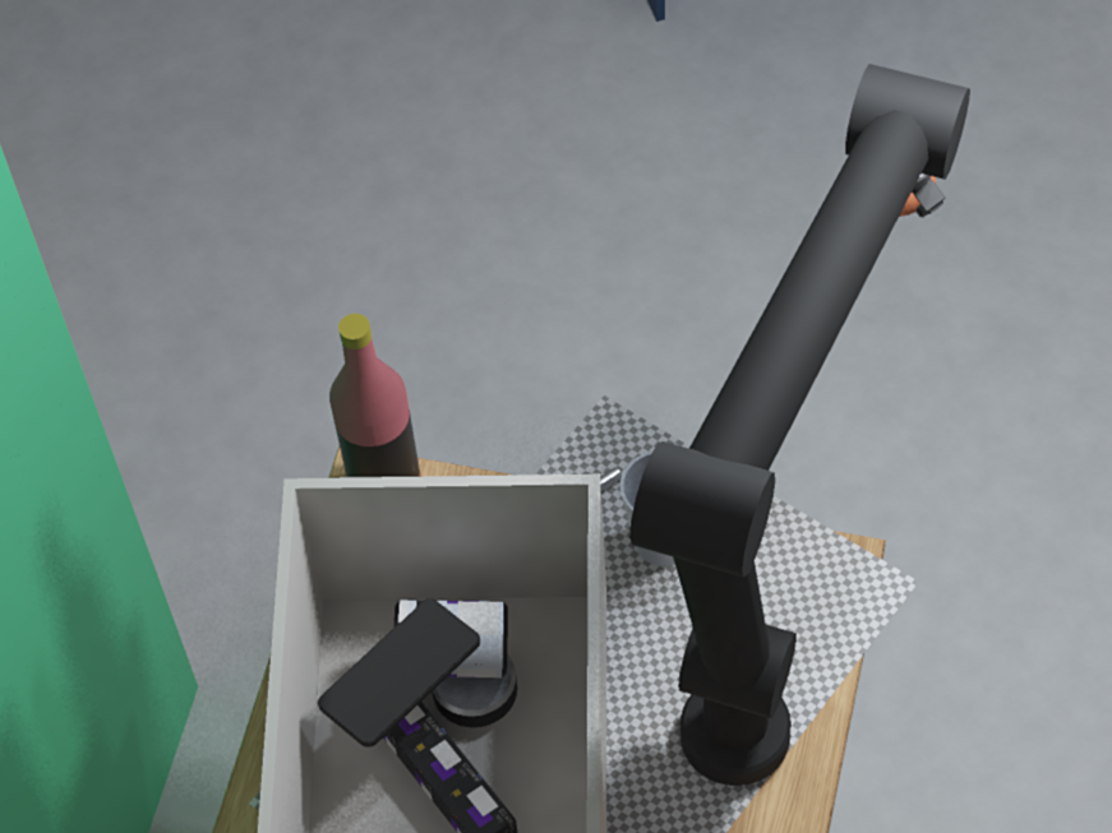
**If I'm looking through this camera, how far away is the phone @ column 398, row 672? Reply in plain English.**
The scene depth at the phone @ column 398, row 672 is 7.9 feet.

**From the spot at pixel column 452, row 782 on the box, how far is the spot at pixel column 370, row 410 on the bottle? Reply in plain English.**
Measured in 3D, the distance from the spot at pixel column 452, row 782 on the box to the spot at pixel column 370, row 410 on the bottle is 1.2 feet.

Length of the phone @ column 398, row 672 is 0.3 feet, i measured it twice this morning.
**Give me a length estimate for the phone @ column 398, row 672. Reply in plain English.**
The longest visible dimension of the phone @ column 398, row 672 is 0.3 feet.

